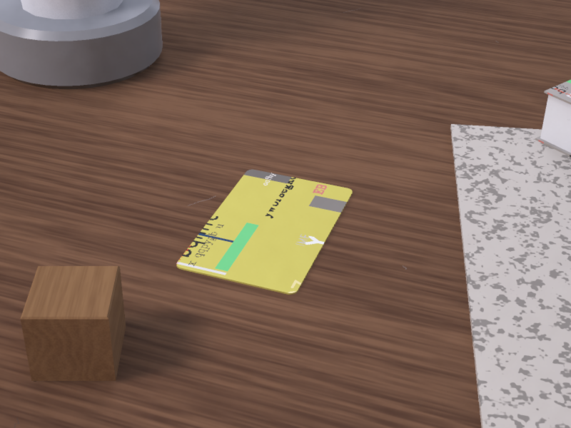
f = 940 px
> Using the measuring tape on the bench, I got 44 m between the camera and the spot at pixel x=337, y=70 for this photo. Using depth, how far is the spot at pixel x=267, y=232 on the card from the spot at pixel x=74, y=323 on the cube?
I'd say 0.118 m.
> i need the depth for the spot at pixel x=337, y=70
Roughly 0.563 m. The 44 m figure must have the wrong number or unit.
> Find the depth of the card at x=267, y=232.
Approximately 0.419 m.
